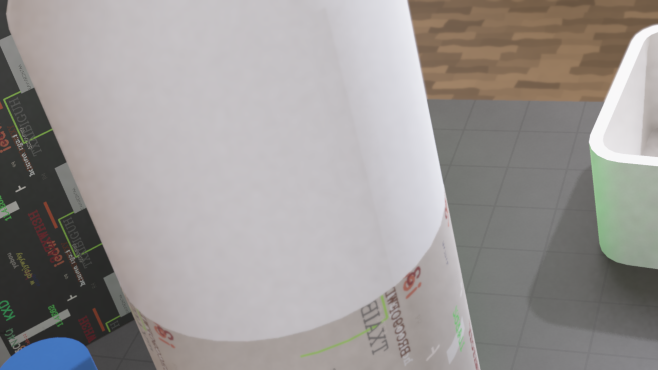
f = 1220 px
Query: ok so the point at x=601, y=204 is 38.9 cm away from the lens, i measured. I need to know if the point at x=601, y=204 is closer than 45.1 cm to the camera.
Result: yes
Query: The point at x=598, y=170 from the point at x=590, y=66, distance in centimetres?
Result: 107.7
